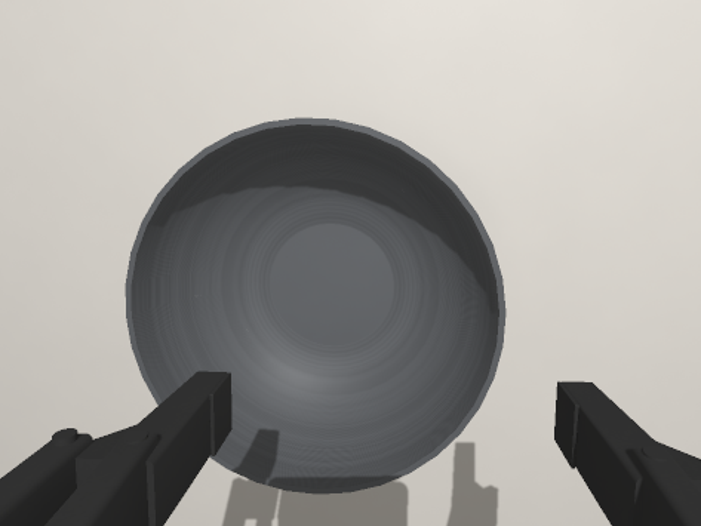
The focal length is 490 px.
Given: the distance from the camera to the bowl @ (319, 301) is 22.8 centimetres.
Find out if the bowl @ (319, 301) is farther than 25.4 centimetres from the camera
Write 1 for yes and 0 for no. 0
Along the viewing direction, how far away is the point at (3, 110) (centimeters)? 23.6 centimetres.
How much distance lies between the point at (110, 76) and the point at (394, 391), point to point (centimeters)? 19.2 centimetres.
